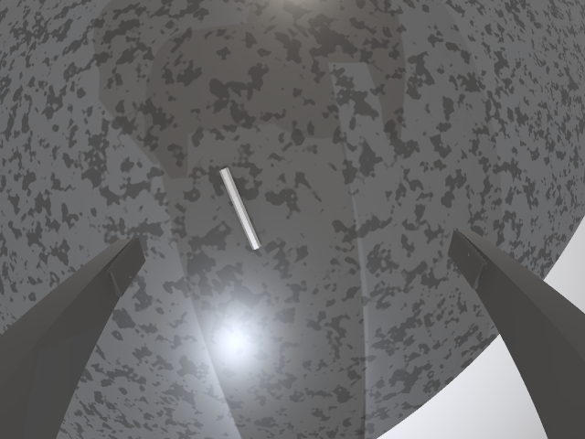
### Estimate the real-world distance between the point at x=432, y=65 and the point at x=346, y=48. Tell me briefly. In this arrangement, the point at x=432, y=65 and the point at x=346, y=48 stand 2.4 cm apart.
2.4 cm, as you mentioned.

